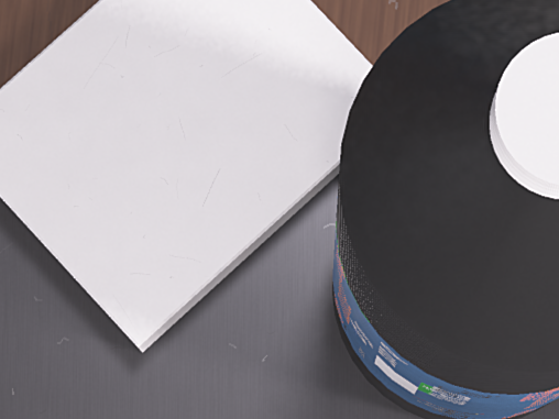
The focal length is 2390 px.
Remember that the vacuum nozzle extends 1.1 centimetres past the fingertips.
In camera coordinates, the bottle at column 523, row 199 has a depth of 47.5 centimetres.
